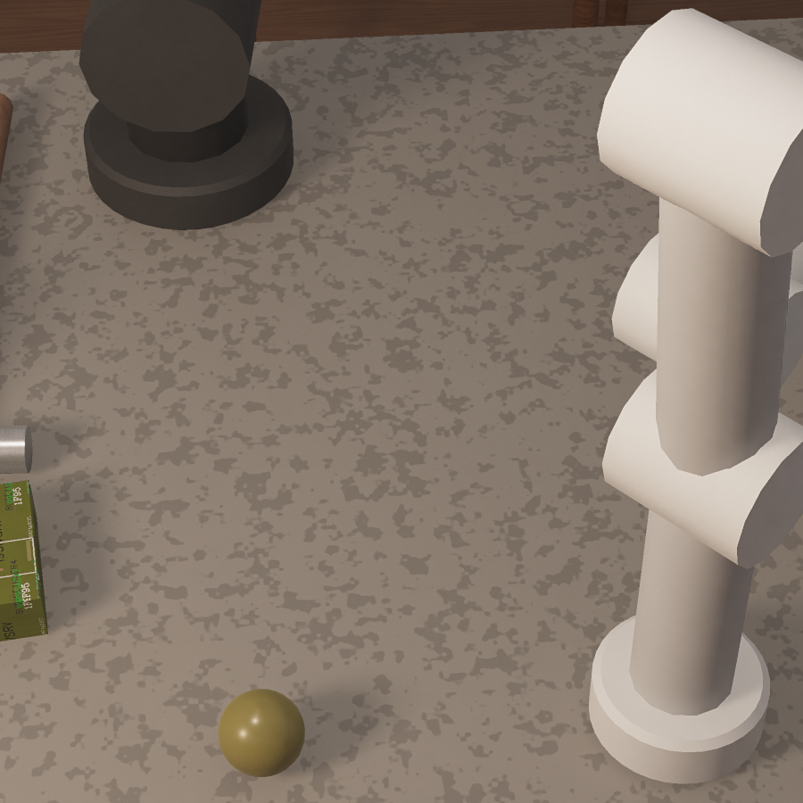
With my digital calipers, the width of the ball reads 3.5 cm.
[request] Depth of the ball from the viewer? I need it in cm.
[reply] 84.7
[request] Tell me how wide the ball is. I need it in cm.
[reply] 3.5
